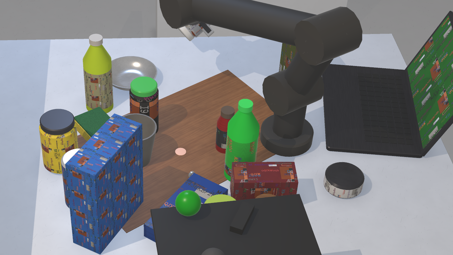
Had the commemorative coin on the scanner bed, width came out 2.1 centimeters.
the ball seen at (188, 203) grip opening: 4 centimeters
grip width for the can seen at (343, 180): 8 centimeters
